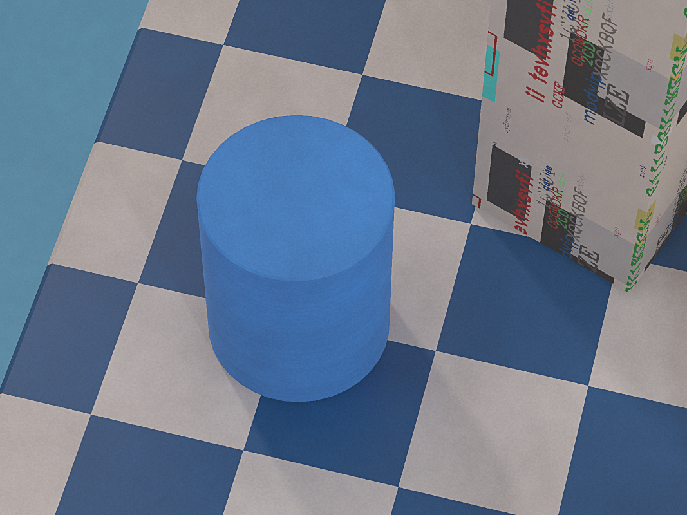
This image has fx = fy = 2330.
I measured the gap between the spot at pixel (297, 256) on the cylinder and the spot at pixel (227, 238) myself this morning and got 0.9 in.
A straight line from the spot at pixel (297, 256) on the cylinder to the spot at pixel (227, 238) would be 0.9 in long.
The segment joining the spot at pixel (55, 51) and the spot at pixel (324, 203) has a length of 50.9 in.
